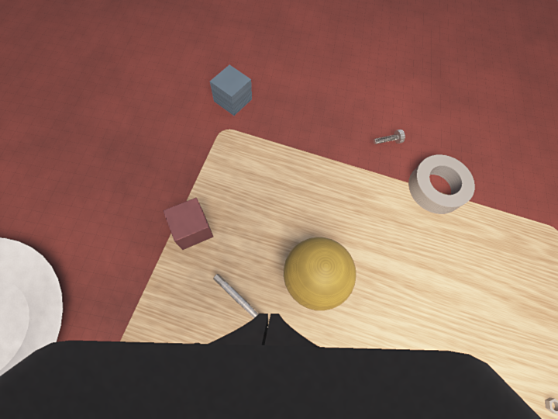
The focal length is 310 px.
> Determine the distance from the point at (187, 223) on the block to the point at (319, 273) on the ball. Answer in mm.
117mm
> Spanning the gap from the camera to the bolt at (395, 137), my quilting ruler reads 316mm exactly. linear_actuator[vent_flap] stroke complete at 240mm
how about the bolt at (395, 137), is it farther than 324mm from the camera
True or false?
False
